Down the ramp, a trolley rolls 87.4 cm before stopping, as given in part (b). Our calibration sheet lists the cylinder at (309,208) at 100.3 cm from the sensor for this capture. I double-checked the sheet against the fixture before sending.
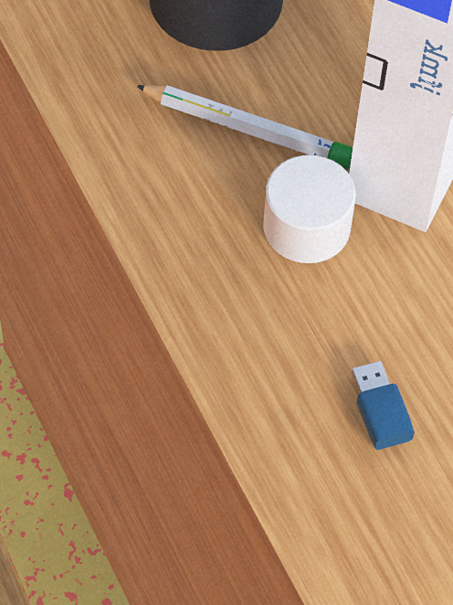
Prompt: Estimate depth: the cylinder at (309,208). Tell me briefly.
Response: From what you told me, 100.3 cm.

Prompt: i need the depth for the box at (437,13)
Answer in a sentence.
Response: That's 88.4 cm.

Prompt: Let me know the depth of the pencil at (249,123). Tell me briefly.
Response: 105.8 cm.

